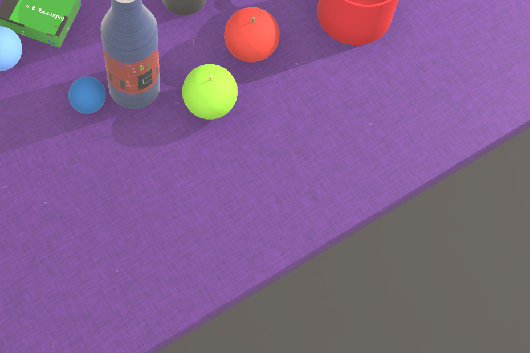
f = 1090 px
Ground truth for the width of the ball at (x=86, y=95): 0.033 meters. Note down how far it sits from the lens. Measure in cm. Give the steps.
Actual size ~ 3.3 cm (from the question)
Endpoints: (68, 95), (105, 95)
Size in the image = 105 - 68 = 37 px
Distance = focal length * actual size / size in the image = 1090 * 3.3 / 37 = 97.2 cm
